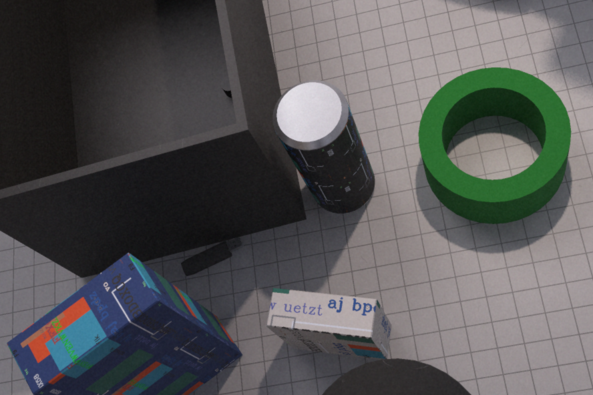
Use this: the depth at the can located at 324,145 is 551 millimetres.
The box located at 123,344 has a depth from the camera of 507 millimetres.
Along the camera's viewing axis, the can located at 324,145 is 551 millimetres out.
